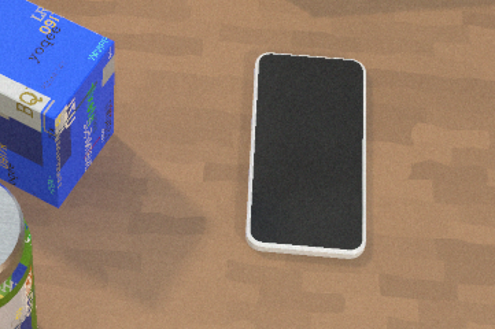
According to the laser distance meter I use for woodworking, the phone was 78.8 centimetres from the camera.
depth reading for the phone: 78.8 centimetres
